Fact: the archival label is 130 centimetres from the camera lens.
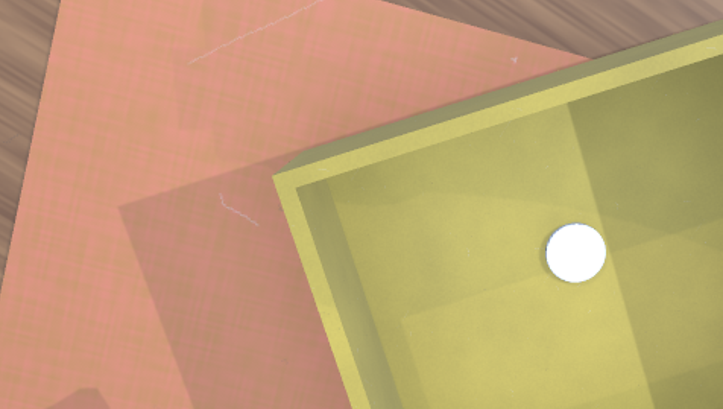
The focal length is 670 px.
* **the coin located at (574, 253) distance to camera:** 23.2 centimetres
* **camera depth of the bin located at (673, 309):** 23.5 centimetres
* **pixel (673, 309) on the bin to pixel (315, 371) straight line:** 13.1 centimetres
